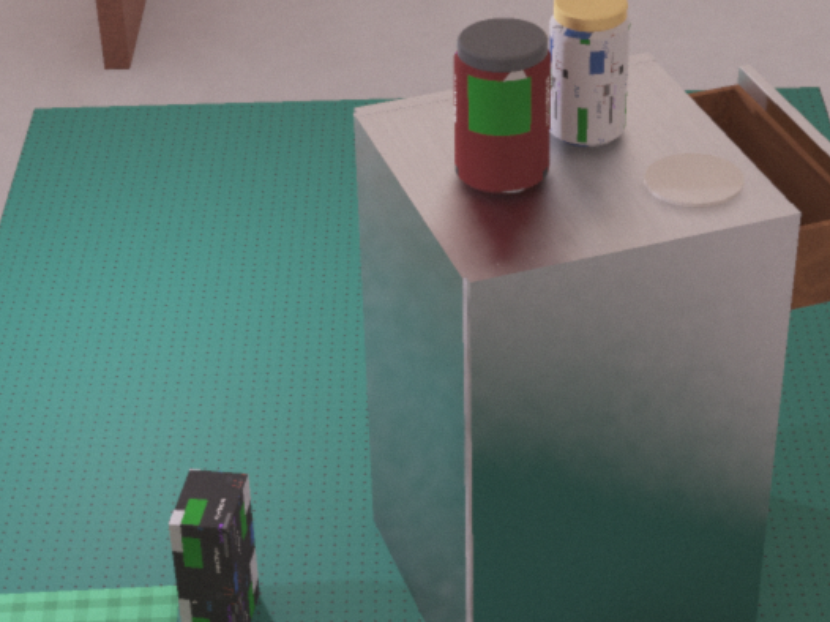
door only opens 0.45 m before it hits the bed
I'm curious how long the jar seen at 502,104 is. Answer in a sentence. Along its longest axis, the jar seen at 502,104 measures 0.15 m.
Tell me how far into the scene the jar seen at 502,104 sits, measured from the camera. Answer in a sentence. In camera coordinates, the jar seen at 502,104 has a depth of 1.79 m.
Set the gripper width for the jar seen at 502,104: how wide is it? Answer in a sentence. Width-wise, the jar seen at 502,104 comes in at 0.08 m.
